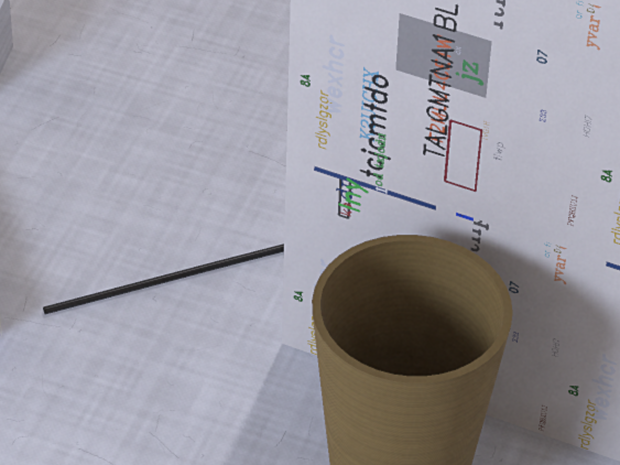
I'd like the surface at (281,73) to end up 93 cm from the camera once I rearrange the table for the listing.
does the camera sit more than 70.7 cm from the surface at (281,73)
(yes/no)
Yes
